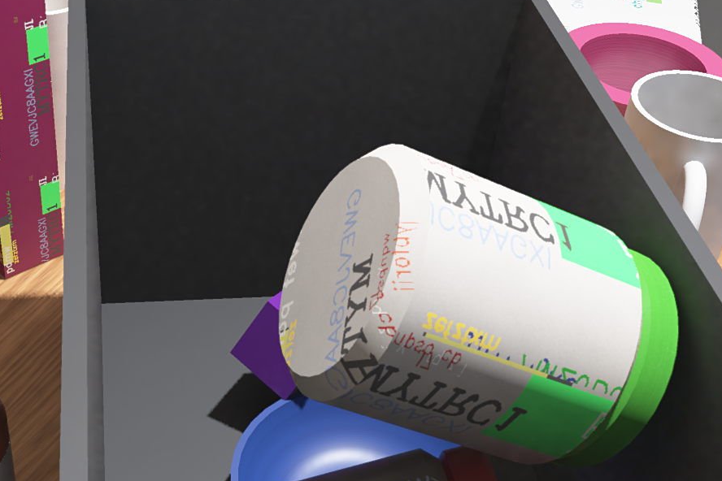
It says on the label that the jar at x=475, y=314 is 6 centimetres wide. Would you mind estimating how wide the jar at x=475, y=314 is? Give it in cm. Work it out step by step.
Physical size ≈ 6.0 cm (given)
There's nothing to calculate: the width is 6.0 cm.
